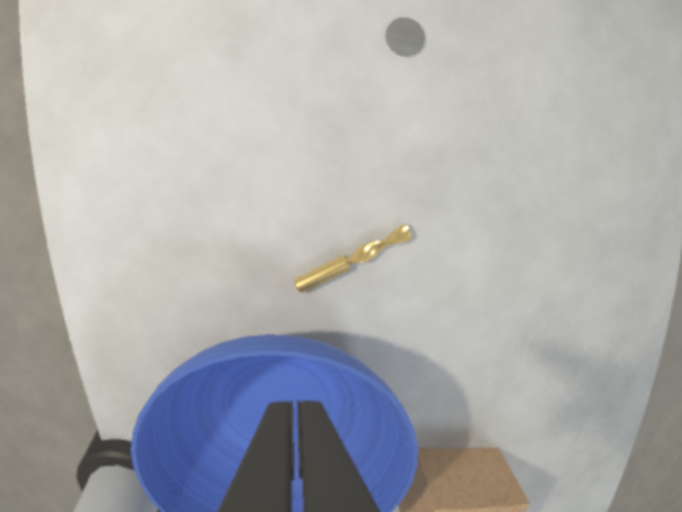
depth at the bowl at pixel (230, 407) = 34.2 cm
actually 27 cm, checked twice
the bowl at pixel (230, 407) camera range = 27 cm
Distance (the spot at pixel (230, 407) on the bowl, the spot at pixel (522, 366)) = 18.2 cm
